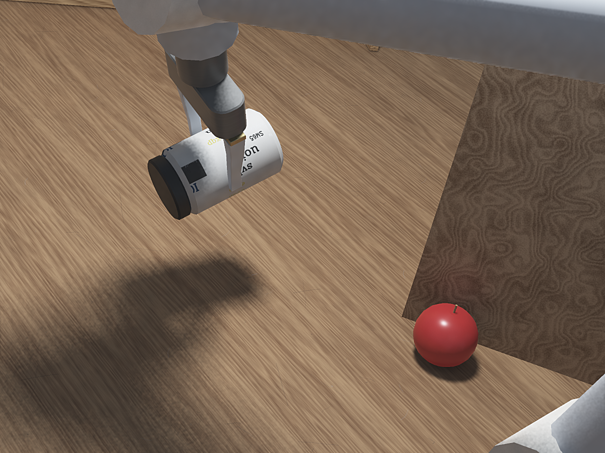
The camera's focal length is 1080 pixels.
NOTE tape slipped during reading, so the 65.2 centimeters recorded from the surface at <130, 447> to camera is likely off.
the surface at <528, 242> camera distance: 113.3 centimeters
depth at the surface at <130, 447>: 99.2 centimeters
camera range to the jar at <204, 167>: 106.4 centimeters
